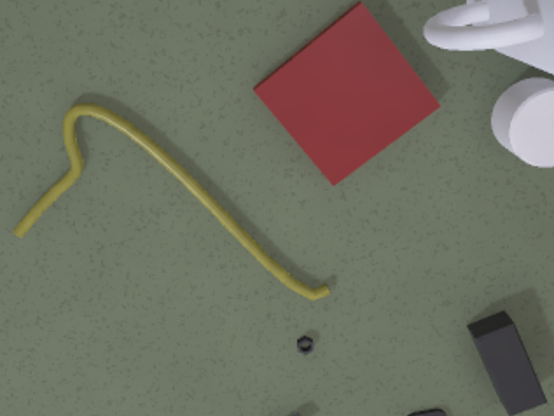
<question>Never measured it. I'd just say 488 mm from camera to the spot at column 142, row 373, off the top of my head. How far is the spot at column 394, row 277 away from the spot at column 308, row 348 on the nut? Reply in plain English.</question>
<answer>The distance from the spot at column 308, row 348 on the nut to the spot at column 394, row 277 is 69 mm.</answer>
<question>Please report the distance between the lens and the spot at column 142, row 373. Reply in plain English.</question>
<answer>The spot at column 142, row 373 sits 448 mm from the camera.</answer>
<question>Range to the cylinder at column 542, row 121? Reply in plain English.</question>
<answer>The range from the camera to the cylinder at column 542, row 121 is 378 mm.</answer>
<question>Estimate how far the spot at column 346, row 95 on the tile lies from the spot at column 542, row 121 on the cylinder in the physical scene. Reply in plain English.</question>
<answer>The distance from the spot at column 542, row 121 on the cylinder to the spot at column 346, row 95 on the tile is 99 mm.</answer>
